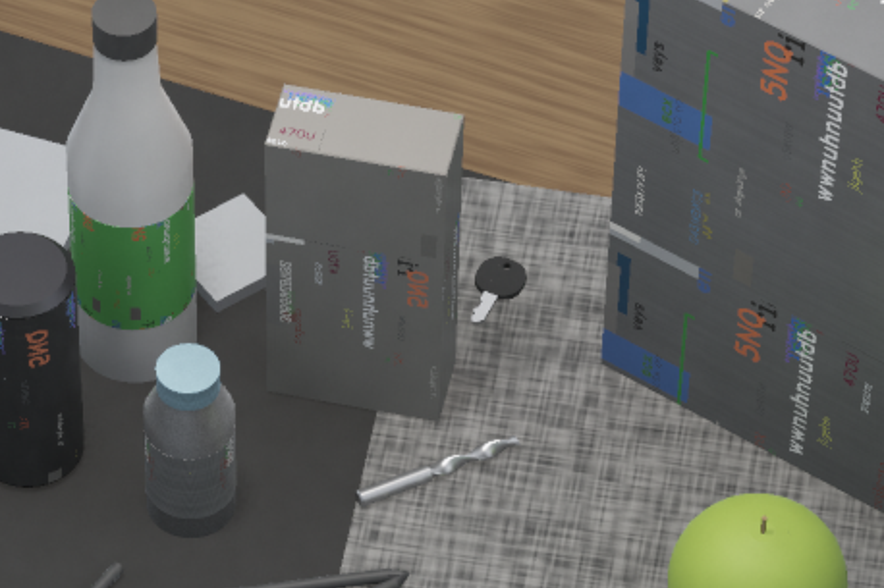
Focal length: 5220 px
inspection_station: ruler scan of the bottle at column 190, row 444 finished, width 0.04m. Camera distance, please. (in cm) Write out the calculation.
Physical size: about 4.0 cm (from the question)
Endpoints: (145, 440), (234, 440)
Size in the image = 234 - 145 = 89 px
Depth = focal length * physical size / size in the image = 5220 * 4.0 / 89 = 234.6 cm
